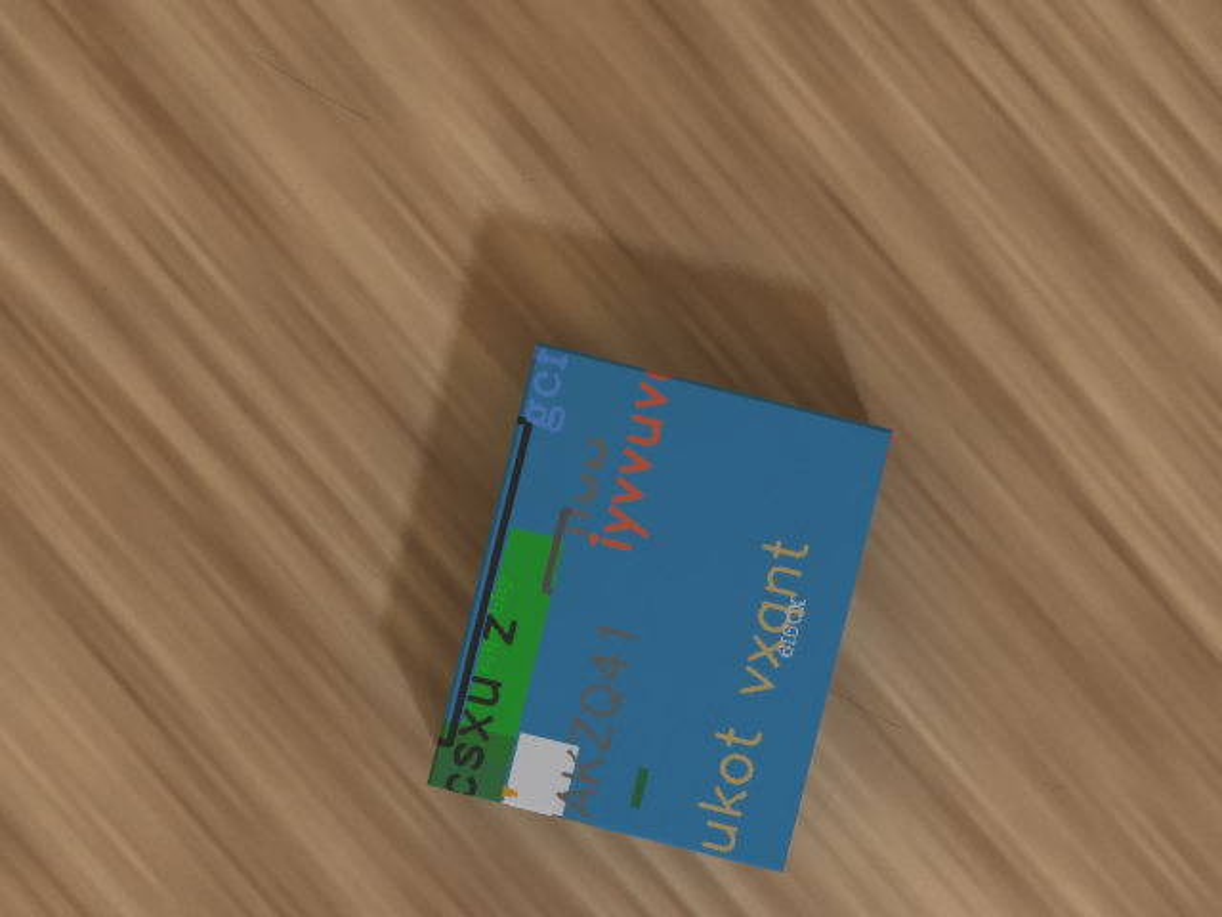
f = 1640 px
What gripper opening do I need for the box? 69 millimeters.
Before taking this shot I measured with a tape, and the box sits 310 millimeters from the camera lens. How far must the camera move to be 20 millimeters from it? 290 millimeters.
